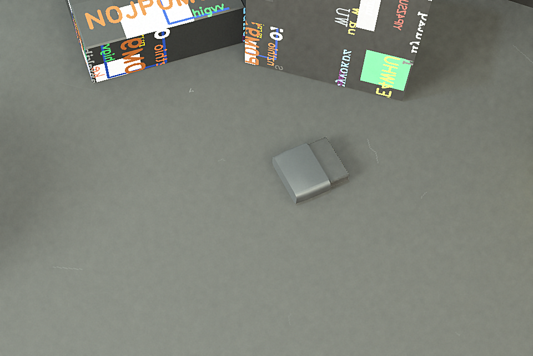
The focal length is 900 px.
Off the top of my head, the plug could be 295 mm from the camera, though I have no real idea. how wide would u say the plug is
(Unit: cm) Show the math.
Distance ≈ 44.1 cm
Edge pixels: (282, 182), (337, 155)
Size in pixels = sqrt((337 - 282)^2 + (182 - 155)^2) = 61 px
True size = distance * size in pixels / focal length = 44.1 * 61 / 900 = 3.0 cm
